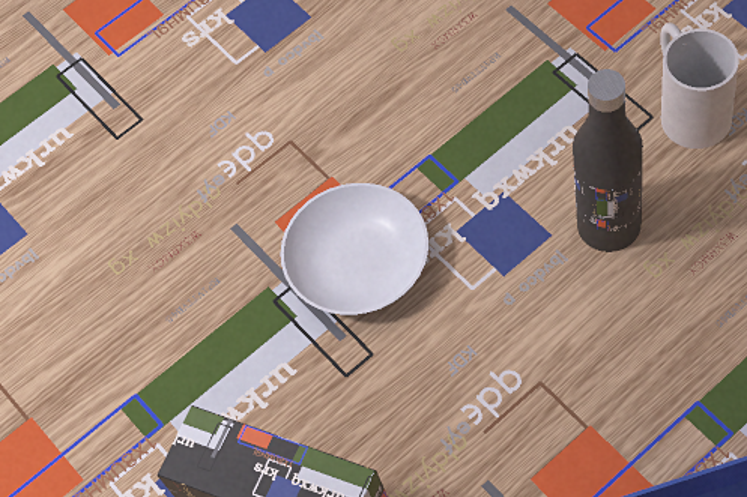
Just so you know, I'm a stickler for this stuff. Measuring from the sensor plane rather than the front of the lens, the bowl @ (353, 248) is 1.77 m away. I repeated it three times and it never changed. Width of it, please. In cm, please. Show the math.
Depth ≈ 177.0 cm (as stated)
Edges: (281, 249), (427, 249)
Size in the image = 427 - 281 = 146 px
Focal length ≈ 1520 px
Physical size = depth · size in the image / focal length = 177.0 · 146 / 1520 = 17.0 cm
